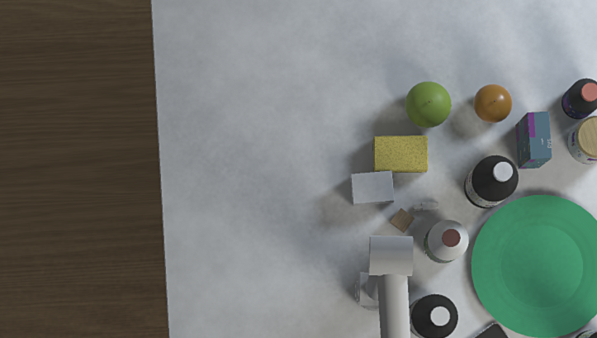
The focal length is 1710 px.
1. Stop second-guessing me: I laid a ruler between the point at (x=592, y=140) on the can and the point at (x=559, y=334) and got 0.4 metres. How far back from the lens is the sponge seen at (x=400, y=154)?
Around 3.46 metres.
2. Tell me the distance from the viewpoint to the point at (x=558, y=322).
Around 3.45 metres.
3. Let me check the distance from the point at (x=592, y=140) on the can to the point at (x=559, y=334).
0.4 metres.
